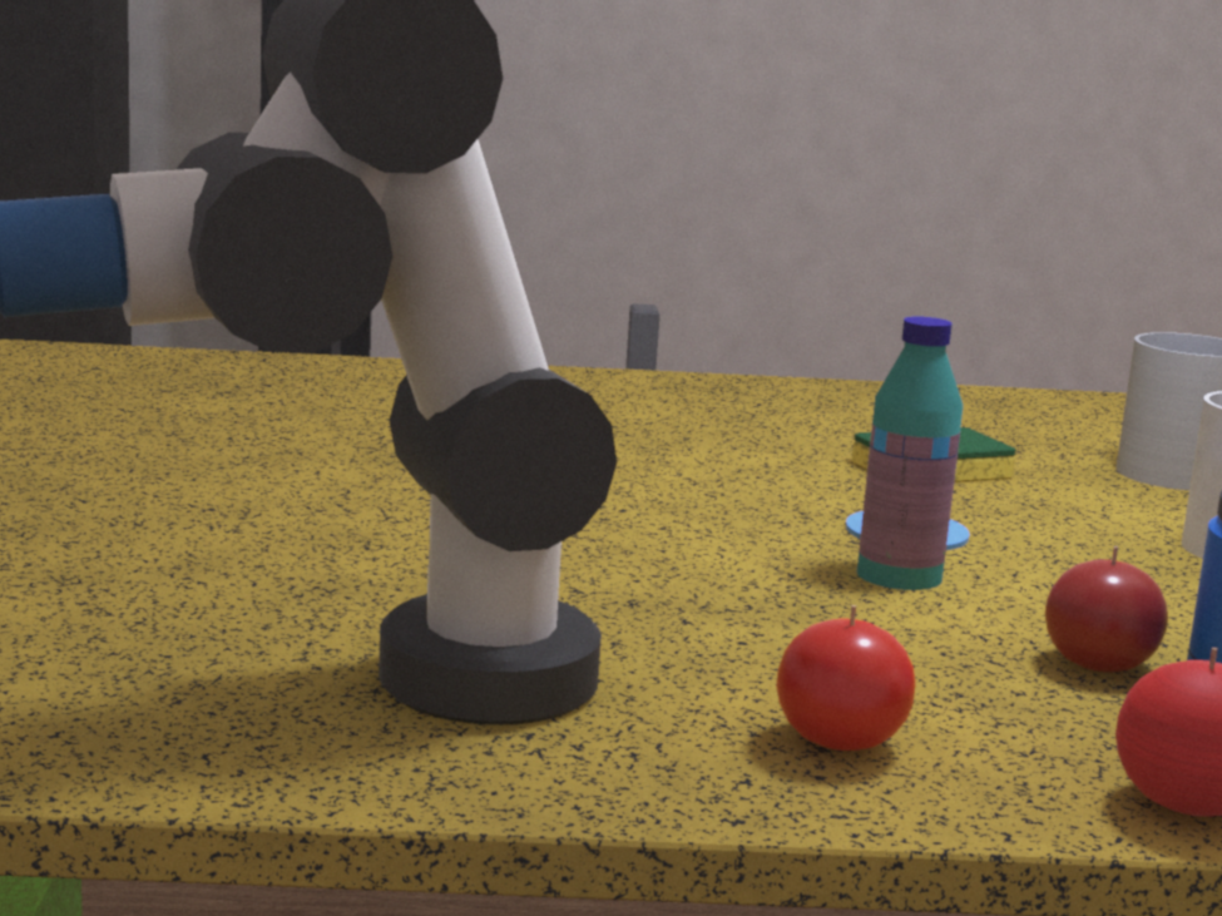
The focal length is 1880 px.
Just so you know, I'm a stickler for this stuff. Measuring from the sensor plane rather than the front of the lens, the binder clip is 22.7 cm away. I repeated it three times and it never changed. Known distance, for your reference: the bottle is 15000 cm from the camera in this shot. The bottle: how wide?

5.4 cm

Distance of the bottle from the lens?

15000 cm can't be right. It looks like about 117.9 cm.

